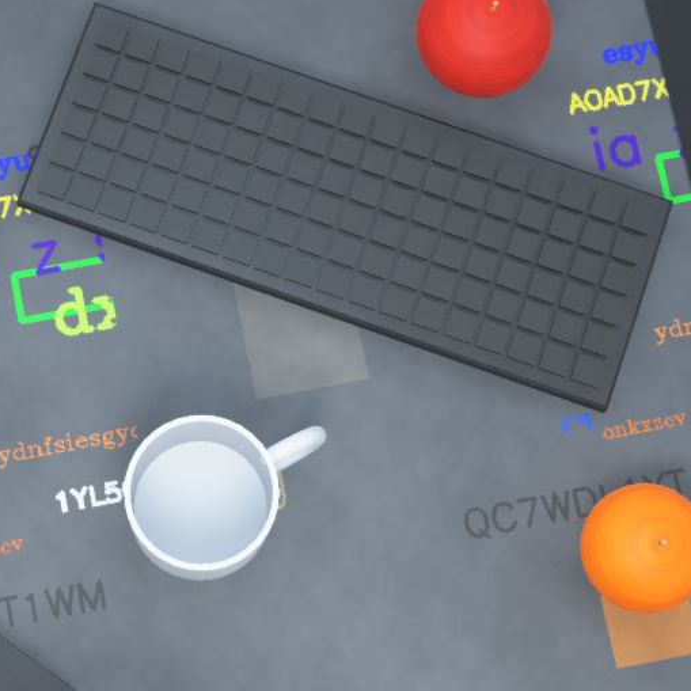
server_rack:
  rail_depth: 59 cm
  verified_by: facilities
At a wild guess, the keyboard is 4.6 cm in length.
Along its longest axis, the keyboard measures 35.6 cm.
